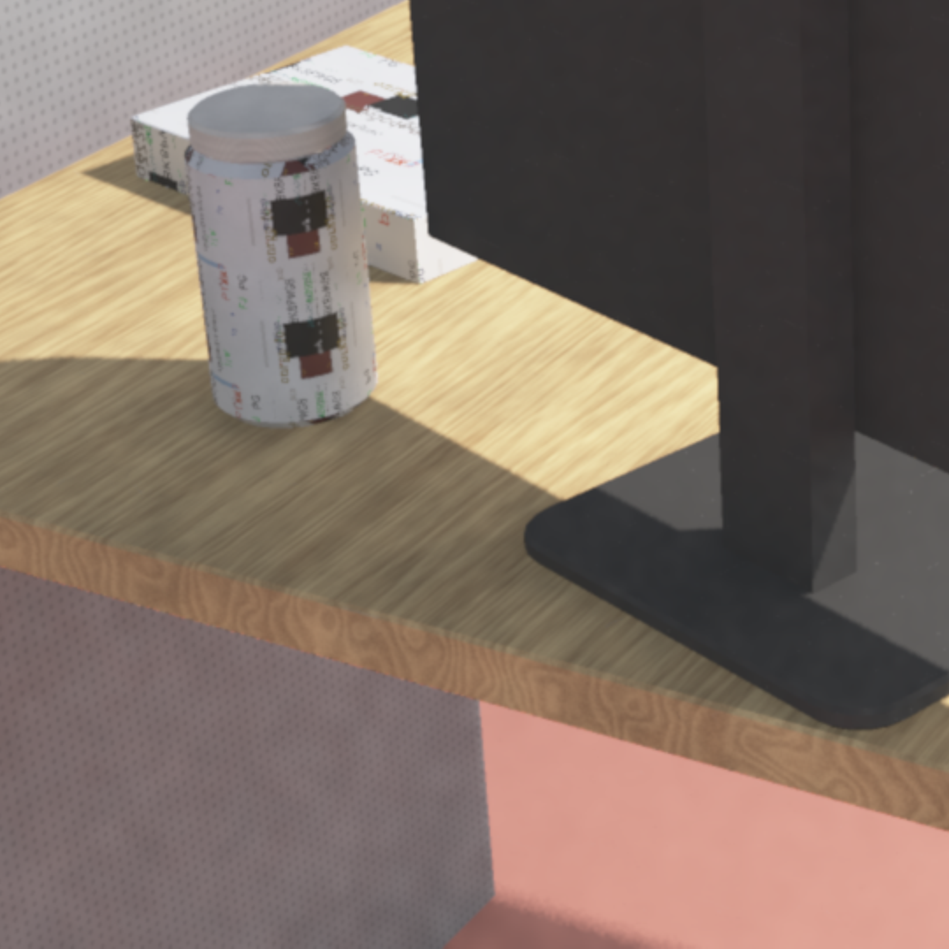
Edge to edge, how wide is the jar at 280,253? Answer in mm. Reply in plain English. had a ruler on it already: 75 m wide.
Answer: About 75 millimetres, going by the photo. Is 75 m a typo?
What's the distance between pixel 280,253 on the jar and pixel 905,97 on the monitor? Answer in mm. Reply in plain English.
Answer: Close to 355 millimetres.
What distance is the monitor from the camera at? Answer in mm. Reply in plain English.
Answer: It's 1016 millimetres away.
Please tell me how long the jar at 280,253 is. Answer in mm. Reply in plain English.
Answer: Around 159 millimetres, longest side.
